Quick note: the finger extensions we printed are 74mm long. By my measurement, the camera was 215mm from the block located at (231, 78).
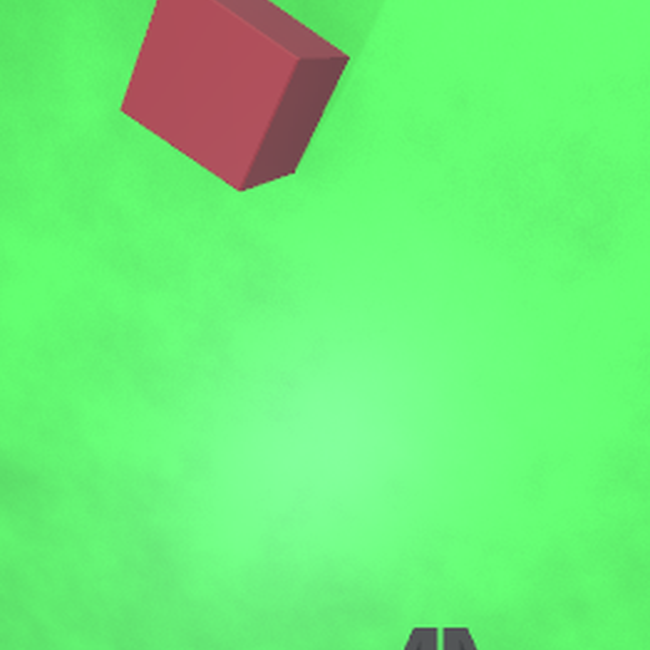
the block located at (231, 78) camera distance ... 215mm
